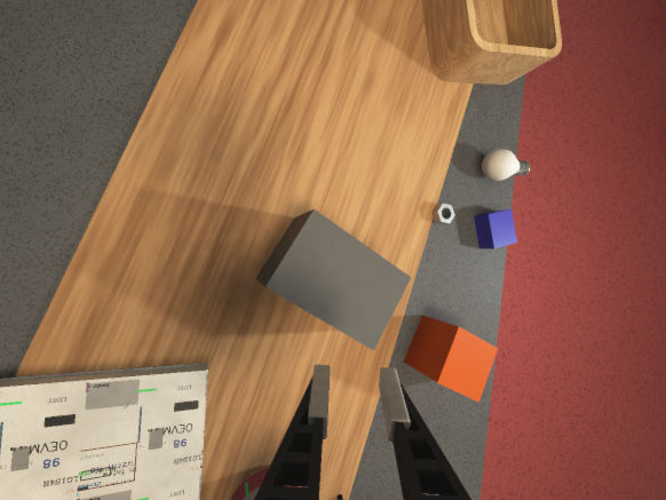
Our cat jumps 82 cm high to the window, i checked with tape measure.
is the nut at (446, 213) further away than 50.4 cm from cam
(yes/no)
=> No
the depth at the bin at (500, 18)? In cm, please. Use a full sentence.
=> Relative to the camera, the bin at (500, 18) sits at a depth of 34.6 cm.
